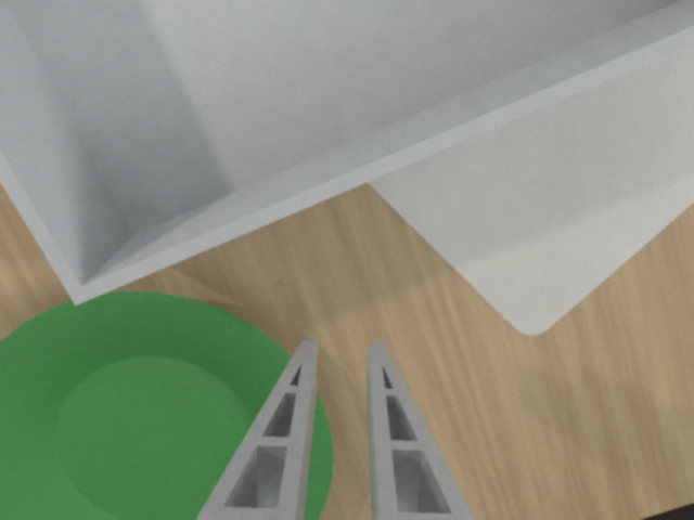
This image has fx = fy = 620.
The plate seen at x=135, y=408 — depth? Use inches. around 10 inches
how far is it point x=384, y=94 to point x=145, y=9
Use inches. around 3.4 inches
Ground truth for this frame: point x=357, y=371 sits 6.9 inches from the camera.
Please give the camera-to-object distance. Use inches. 6.9 inches
